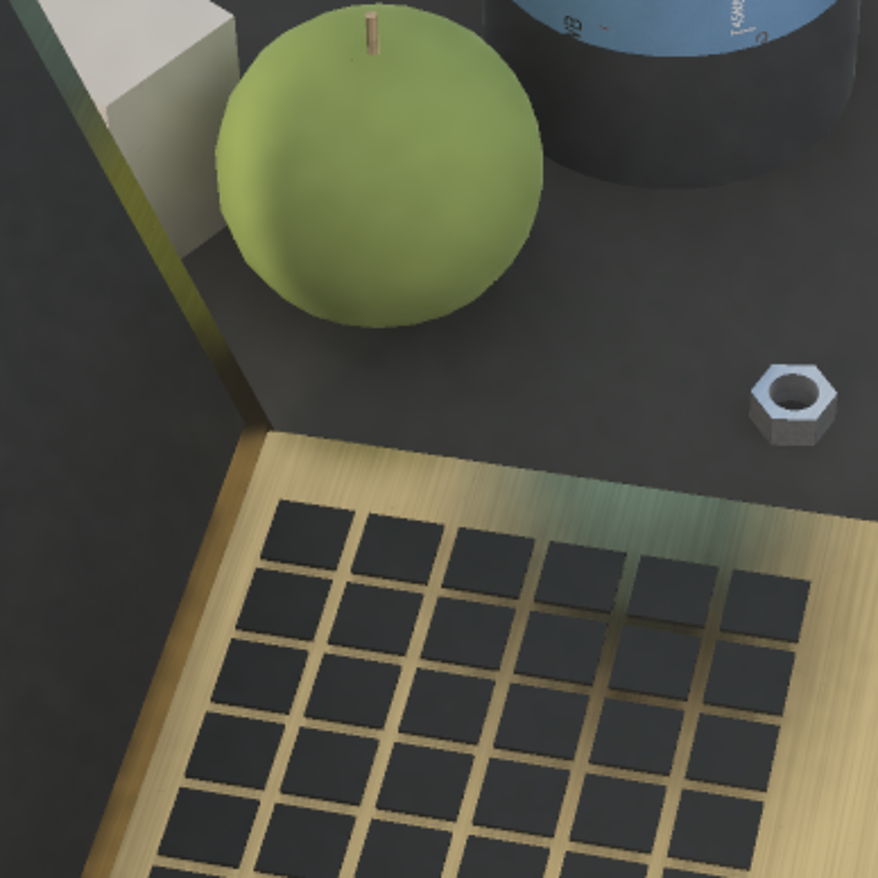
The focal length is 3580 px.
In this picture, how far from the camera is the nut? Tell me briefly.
Around 77.3 cm.
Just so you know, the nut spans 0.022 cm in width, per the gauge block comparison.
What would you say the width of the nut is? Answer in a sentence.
About 1.8 cm, going by the photo. Is 0.022 cm a typo?
